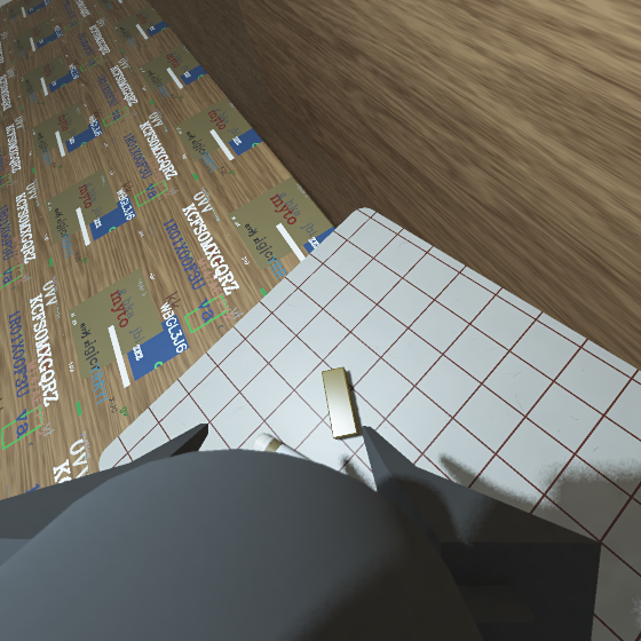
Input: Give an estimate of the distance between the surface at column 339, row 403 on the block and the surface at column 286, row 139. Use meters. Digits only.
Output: 1.435
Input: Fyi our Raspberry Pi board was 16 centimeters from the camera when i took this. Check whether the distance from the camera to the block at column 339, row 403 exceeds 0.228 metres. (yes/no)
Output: Yes
